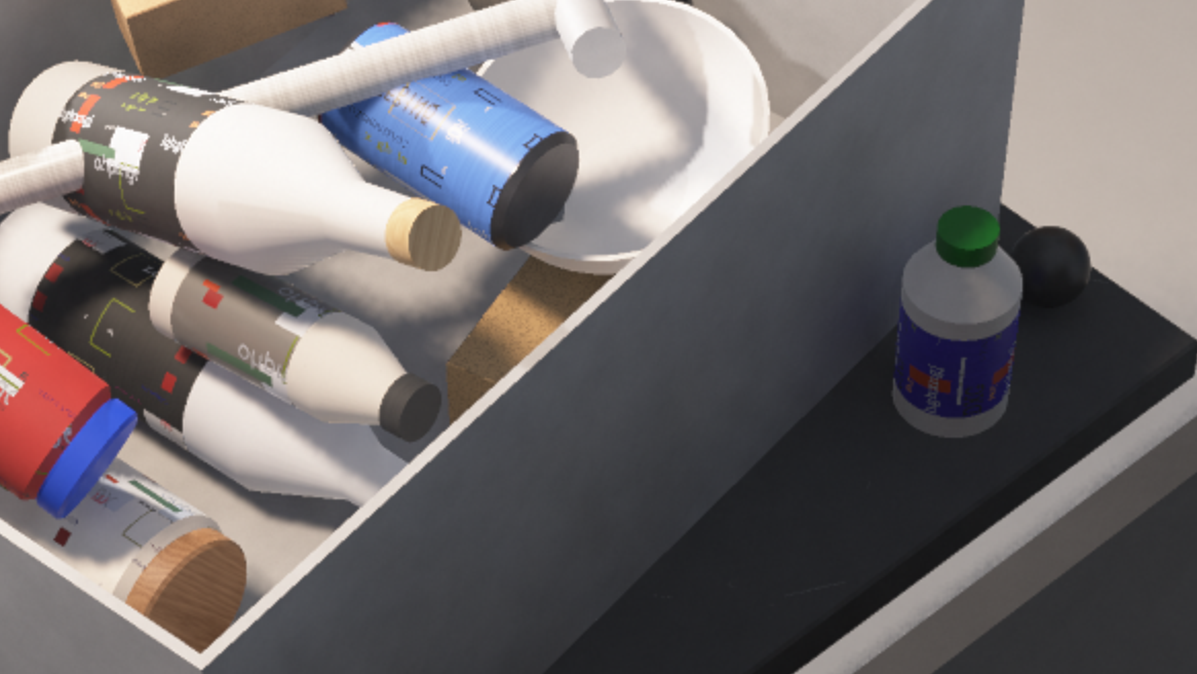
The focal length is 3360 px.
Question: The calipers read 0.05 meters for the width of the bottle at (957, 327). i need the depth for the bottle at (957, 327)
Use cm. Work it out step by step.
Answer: True size ≈ 5.0 cm (your figure)
Endpoints: (901, 315), (1017, 327)
Size in the image = sqrt((1017 - 901)^2 + (327 - 315)^2) = 117 px
Distance = focal length * true size / size in the image = 3360 * 5.0 / 117 = 143.6 cm
